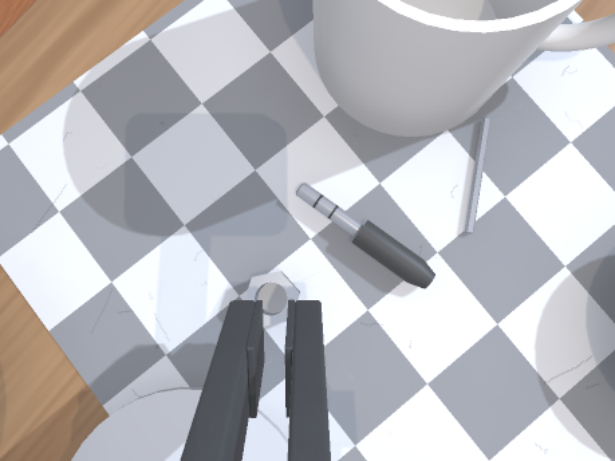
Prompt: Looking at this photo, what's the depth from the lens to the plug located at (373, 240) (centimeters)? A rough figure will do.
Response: ~18 centimetres

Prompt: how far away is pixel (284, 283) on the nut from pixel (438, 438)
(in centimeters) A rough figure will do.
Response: ~9 centimetres

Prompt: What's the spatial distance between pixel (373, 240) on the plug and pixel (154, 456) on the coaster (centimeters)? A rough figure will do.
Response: ~12 centimetres

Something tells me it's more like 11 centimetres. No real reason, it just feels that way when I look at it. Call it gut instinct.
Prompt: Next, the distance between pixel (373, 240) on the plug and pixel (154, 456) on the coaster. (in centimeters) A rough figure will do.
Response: ~12 centimetres

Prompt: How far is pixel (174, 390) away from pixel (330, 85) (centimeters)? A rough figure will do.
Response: ~14 centimetres

